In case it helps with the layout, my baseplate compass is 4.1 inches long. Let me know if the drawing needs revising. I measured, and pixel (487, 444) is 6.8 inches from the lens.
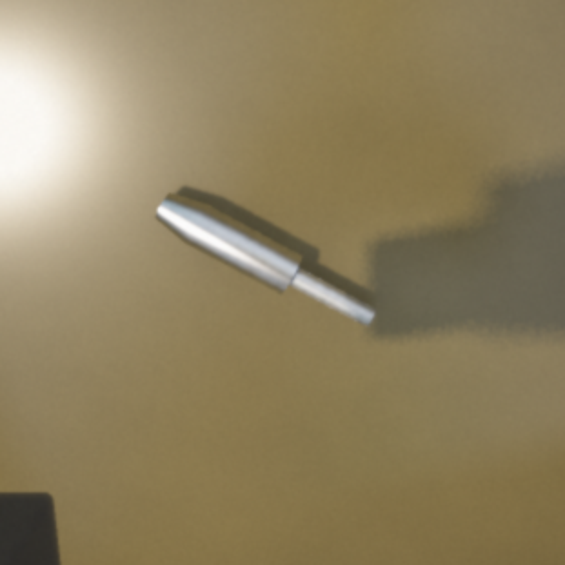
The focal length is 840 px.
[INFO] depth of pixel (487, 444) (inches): 6.8
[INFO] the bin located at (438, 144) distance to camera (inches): 6.1
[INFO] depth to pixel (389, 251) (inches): 6.4
